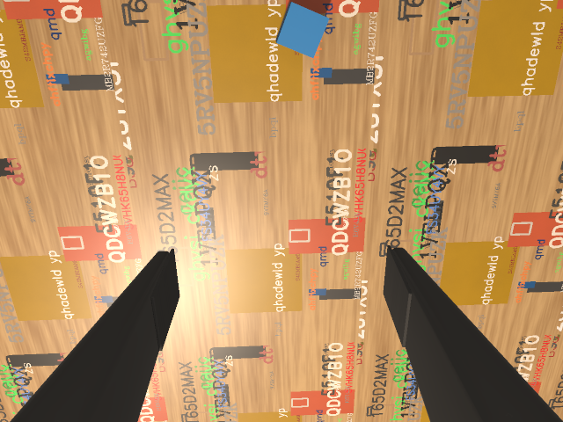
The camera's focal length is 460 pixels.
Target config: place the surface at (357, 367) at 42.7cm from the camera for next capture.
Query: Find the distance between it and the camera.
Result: Approximately 47.9cm
